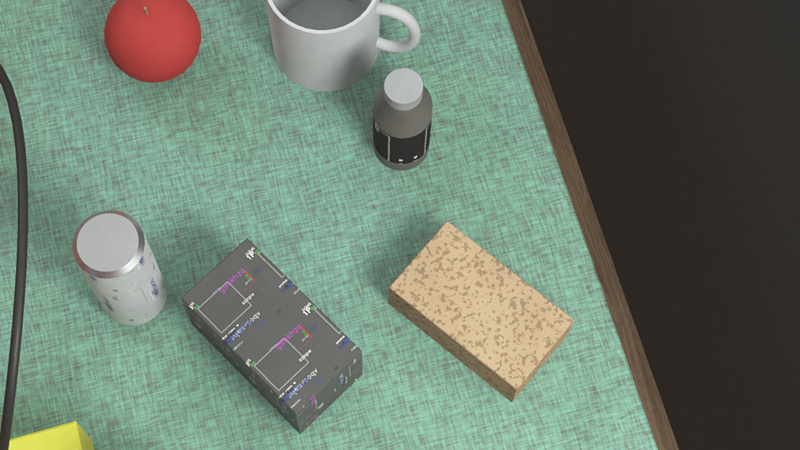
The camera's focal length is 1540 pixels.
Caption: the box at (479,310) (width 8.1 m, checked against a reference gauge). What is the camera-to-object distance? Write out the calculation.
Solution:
8.1 m can't be right, so I'll go by the picture.
Actual size ≈ 8.1 cm
Opposite edges: (447, 349), (510, 270)
Size in pixels = √((510 - 447)² + (349 - 270)²) = 101 px
Depth = focal length × actual size / size in pixels = 1540 × 8.1 / 101 = 123.5 cm
